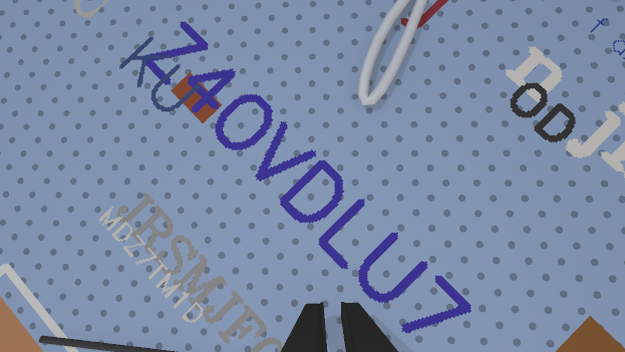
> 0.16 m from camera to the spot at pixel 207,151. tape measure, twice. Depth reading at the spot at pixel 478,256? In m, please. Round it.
0.15 m
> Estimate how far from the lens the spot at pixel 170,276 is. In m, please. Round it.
0.15 m
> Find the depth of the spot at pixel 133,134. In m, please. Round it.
0.16 m
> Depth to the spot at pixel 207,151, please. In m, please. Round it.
0.16 m
